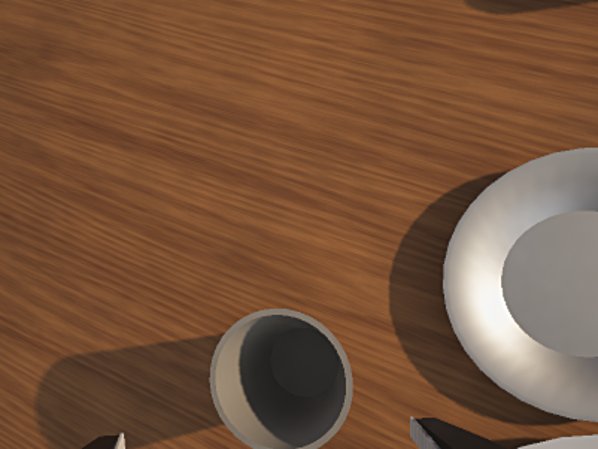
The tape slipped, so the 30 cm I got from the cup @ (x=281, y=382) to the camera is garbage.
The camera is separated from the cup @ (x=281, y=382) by 30.5 cm.
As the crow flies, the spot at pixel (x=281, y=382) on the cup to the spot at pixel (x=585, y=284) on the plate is 17.6 cm.
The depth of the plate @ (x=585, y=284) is 28.7 cm.
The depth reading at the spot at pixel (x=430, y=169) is 31.3 cm.
